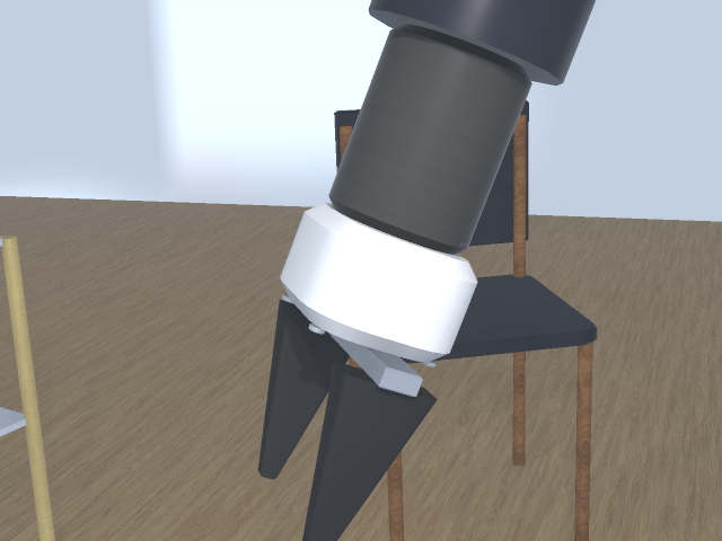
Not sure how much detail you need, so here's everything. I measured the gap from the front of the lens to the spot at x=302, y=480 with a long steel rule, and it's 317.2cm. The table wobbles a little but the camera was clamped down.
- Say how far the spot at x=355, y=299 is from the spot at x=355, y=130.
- 6.8cm
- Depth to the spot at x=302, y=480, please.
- 317.2cm
